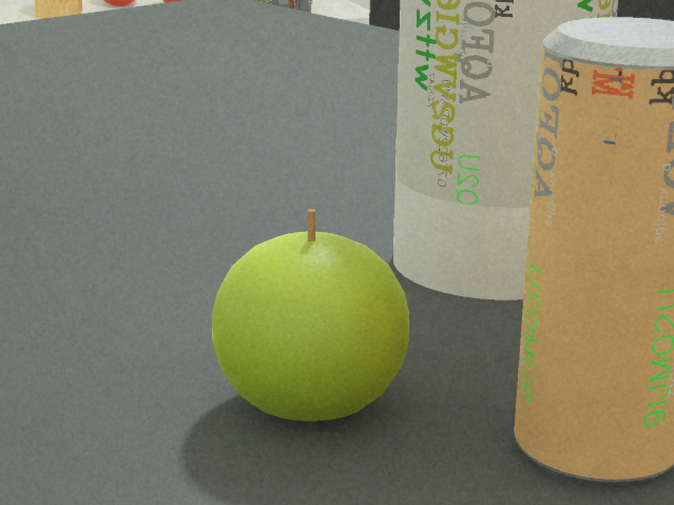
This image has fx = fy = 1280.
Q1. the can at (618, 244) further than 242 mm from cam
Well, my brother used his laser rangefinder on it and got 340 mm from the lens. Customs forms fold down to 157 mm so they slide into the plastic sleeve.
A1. Yes.

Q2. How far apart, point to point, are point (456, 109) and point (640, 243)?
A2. 156 mm.

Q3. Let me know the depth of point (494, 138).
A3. 480 mm.

